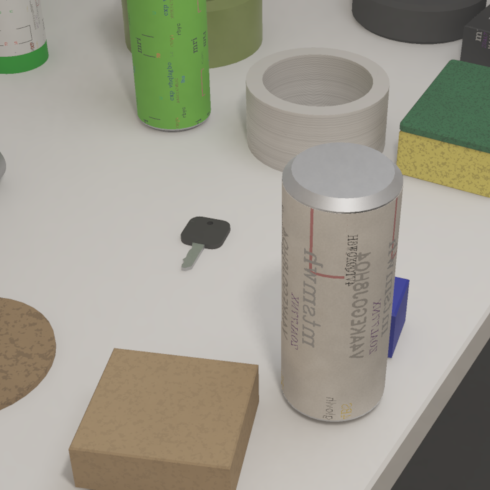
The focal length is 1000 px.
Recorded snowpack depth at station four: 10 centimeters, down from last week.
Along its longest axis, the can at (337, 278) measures 13.8 centimeters.
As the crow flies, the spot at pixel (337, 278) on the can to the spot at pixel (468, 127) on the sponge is 25.1 centimeters.
